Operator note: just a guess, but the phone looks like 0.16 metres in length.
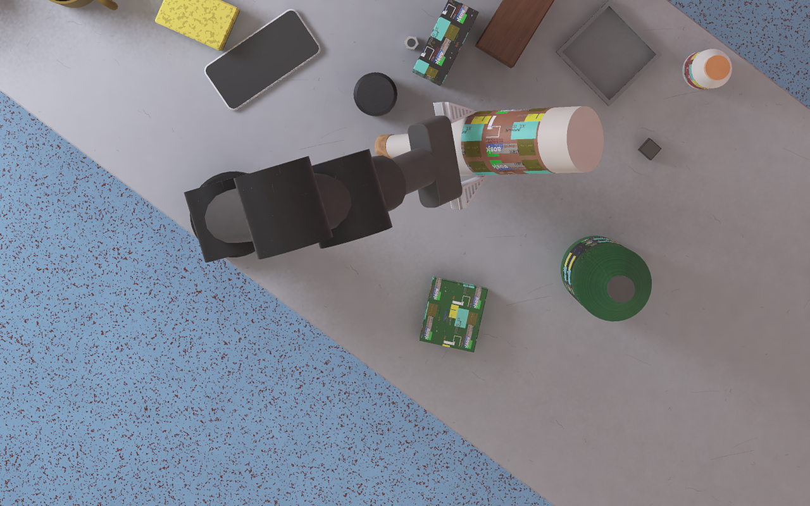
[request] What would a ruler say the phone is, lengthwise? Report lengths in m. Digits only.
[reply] 0.14
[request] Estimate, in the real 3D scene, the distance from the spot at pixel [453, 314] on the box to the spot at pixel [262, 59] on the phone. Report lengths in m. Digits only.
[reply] 0.4
